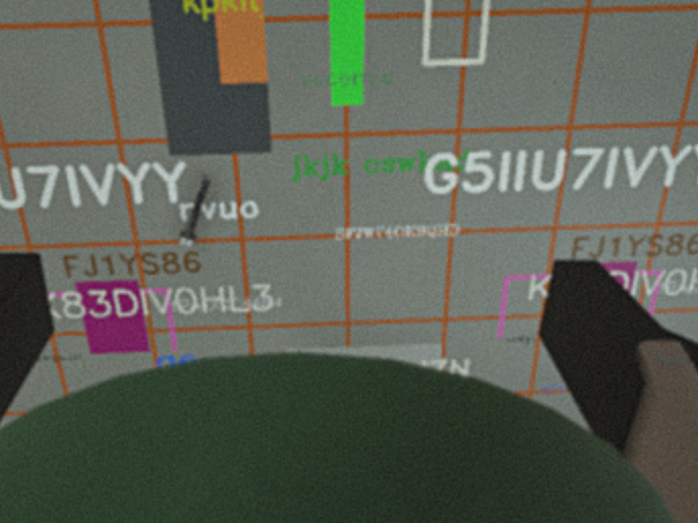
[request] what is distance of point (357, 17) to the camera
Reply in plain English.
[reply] Around 7.2 inches.
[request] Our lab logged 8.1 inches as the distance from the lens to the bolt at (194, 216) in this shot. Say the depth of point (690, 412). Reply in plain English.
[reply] It's 3.5 inches away.
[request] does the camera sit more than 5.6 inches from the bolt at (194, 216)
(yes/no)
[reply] Yes.
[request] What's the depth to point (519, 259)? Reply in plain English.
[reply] Depth: 8.9 inches.
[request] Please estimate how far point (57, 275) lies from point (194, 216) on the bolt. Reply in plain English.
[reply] Straight line: 2.2 inches.
